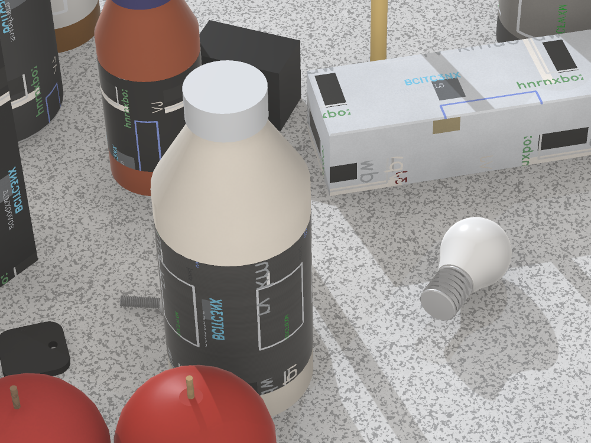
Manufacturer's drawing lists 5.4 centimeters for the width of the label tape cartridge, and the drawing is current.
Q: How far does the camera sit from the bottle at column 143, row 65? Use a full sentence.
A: The range from the camera to the bottle at column 143, row 65 is 71.6 centimeters.
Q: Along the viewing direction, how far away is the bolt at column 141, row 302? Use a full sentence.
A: The range from the camera to the bolt at column 141, row 302 is 71.2 centimeters.
